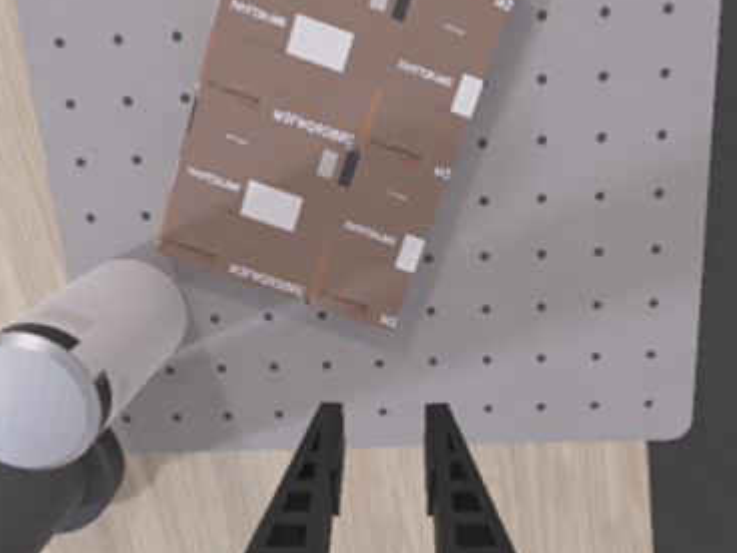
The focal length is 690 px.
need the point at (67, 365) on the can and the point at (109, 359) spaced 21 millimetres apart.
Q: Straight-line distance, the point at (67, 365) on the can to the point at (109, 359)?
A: Approximately 24 millimetres
